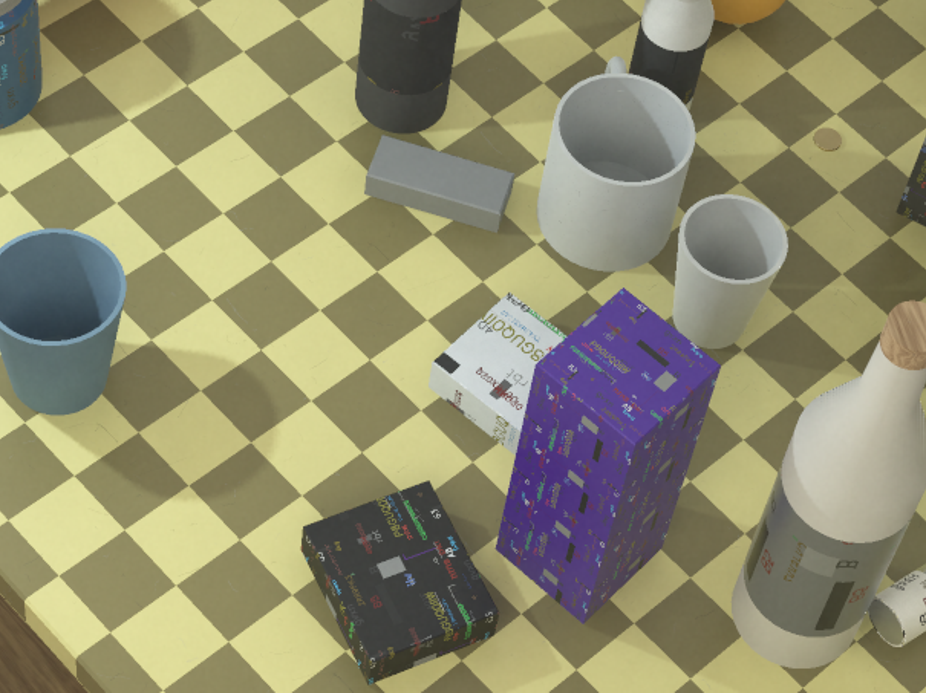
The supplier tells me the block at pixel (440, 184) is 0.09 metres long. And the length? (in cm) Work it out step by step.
Real span ≈ 9.0 cm (your figure)
So the length is 9.0 cm.
